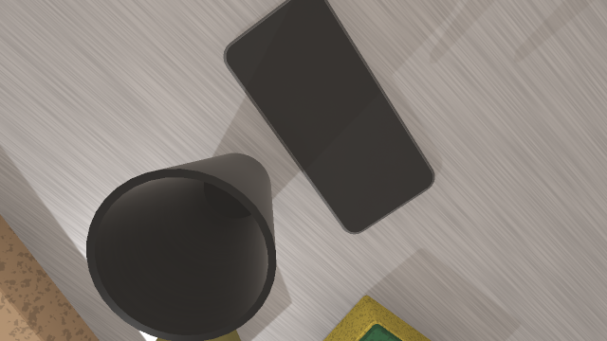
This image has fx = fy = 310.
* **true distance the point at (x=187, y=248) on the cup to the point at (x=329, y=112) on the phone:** 11.4 cm
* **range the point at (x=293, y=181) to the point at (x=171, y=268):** 9.4 cm
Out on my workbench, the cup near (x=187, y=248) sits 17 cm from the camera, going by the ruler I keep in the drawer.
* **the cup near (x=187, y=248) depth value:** 17 cm
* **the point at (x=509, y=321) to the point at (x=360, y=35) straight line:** 24.2 cm
